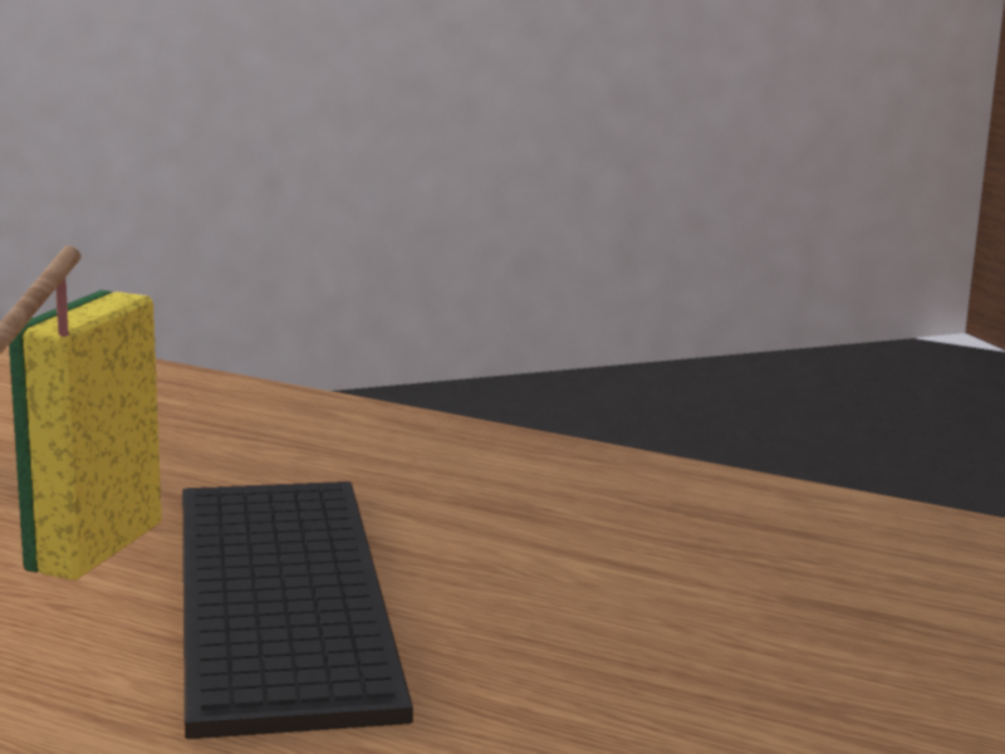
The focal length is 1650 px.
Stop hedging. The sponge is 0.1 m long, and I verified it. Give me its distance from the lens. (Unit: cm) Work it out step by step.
True size = 10.0 cm (your figure)
Opposite edges: (80, 297), (90, 570)
Apparent size = √((90 - 80)² + (570 - 297)²) = 273 px
Depth = focal length · true size / apparent size = 1650 · 10.0 / 273 = 60.4 cm
